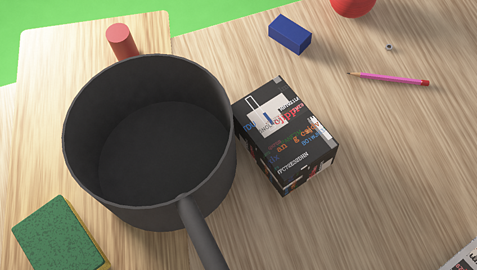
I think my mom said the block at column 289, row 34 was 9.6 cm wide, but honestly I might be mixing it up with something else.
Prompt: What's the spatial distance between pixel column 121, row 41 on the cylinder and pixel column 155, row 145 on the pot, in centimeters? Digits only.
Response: 15.8

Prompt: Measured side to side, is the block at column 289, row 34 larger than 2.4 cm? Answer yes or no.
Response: yes

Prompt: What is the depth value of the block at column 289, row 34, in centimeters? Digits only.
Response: 69.3

